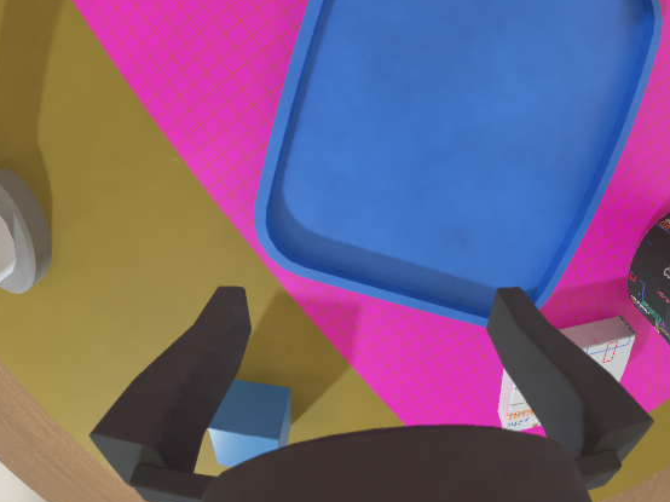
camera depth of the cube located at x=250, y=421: 20.9 cm
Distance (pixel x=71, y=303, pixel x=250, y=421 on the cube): 15.7 cm
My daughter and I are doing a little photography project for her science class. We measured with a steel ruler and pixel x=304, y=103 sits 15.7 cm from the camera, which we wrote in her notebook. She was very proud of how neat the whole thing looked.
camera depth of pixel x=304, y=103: 15.7 cm
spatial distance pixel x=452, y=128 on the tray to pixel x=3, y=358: 45.6 cm
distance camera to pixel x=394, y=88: 15.1 cm
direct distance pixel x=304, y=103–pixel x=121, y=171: 10.9 cm
